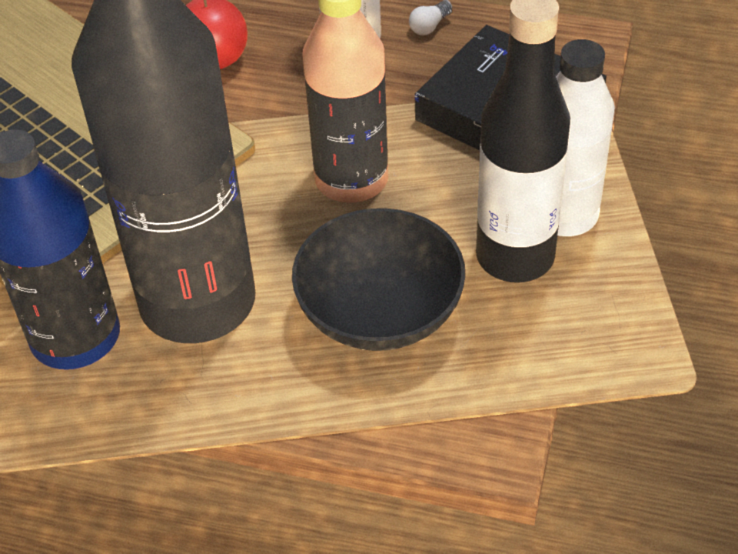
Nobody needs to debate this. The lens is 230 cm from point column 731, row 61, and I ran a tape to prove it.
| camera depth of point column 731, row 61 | 230 cm. |
